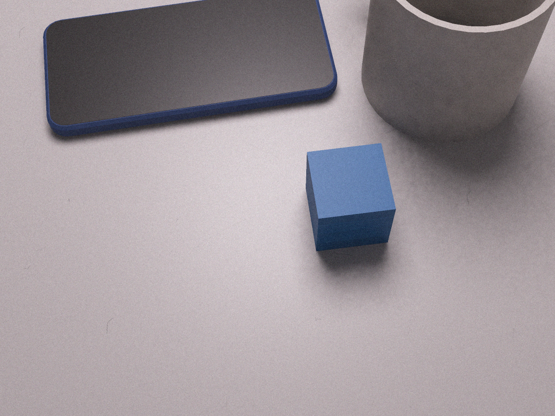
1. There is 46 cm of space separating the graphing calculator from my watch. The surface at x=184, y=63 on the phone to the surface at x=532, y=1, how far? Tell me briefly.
Just about 16.6 cm.
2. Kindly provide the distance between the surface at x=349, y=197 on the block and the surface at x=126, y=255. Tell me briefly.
Roughly 10.4 cm in a straight line.
